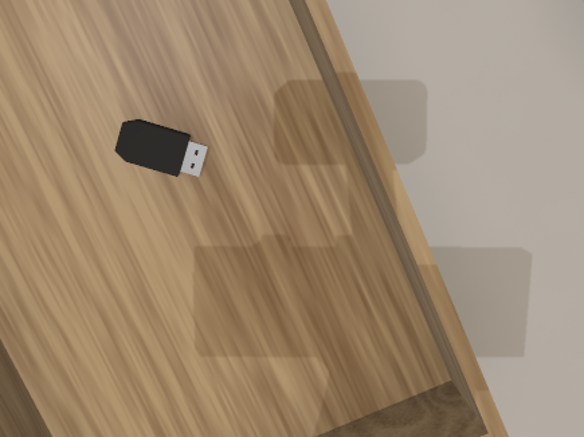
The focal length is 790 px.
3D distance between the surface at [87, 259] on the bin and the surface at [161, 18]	0.115 m.
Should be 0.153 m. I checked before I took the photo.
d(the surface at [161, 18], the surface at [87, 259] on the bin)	0.153 m.
